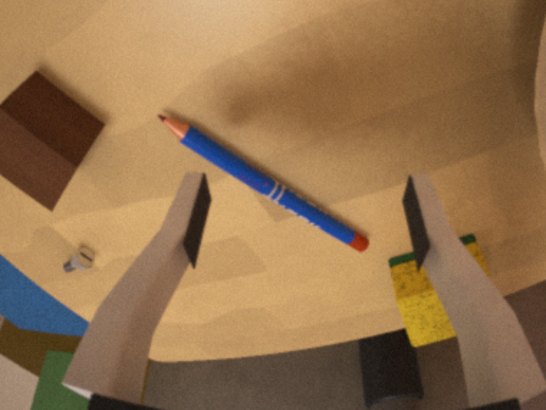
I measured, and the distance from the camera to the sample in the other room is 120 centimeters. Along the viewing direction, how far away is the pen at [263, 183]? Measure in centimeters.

16.6 centimeters.

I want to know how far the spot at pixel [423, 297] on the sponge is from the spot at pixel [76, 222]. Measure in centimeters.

21.5 centimeters.

